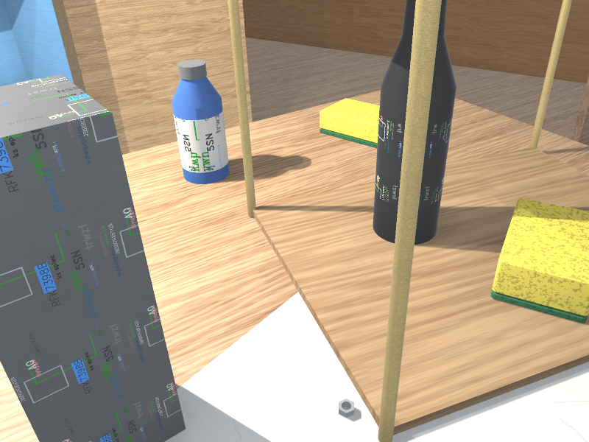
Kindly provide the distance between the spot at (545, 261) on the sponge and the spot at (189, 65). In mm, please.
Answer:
393 mm.
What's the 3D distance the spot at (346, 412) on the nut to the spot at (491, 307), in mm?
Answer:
148 mm.
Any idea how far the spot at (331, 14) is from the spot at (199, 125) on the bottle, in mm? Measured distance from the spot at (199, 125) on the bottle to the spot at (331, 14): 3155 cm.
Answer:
Roughly 3155 mm. The 3155 cm figure must have the wrong number or unit.
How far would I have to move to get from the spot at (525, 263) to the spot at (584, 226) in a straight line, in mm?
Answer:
80 mm.
